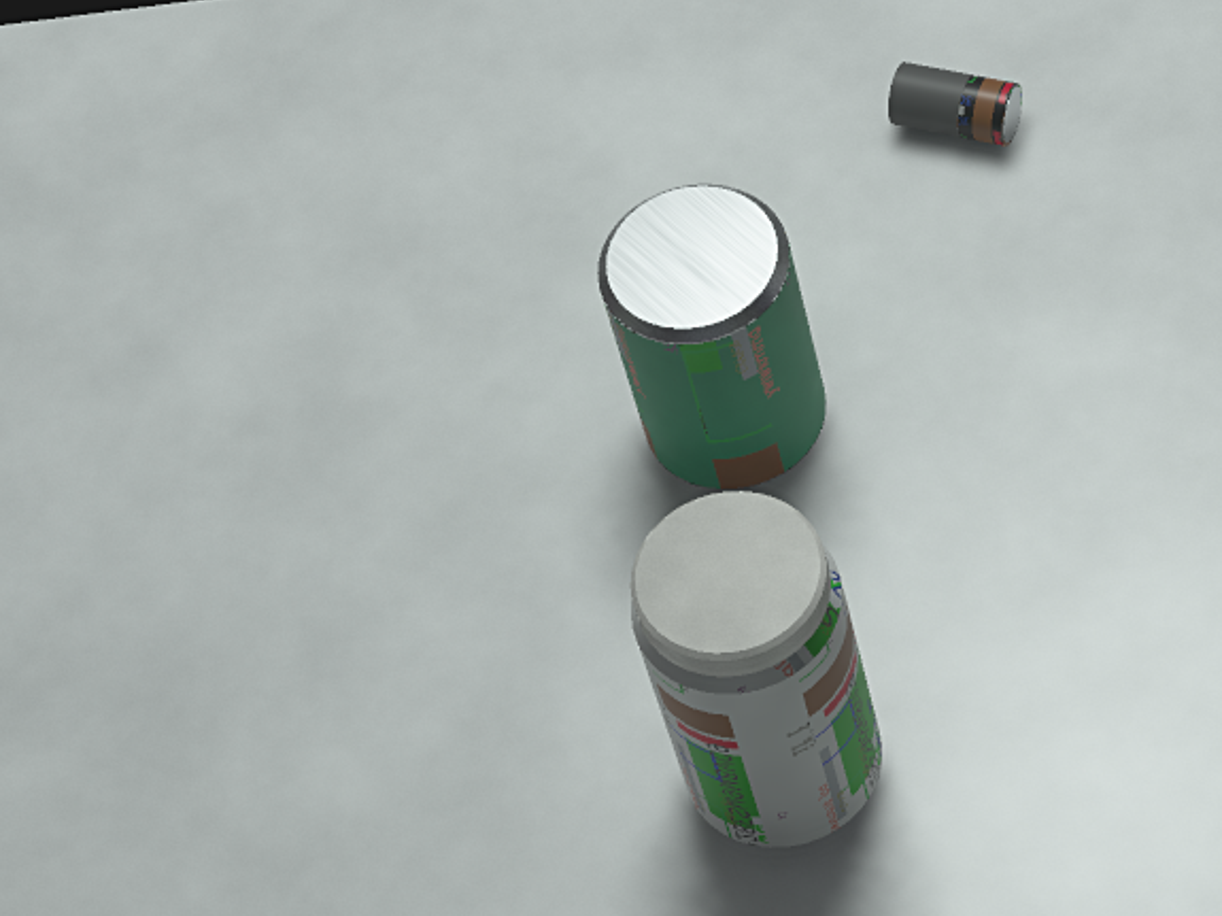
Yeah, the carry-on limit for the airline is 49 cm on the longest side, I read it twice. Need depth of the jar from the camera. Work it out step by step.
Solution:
Real size ≈ 7.4 cm
Edge pixels: (659, 701), (855, 636)
Size in pixels = √((855 - 659)² + (701 - 636)²) = 206 px
Focal length ≈ 4260 px
Depth = focal length × real size / size in pixels = 4260 × 7.4 / 206 = 153.0 cm
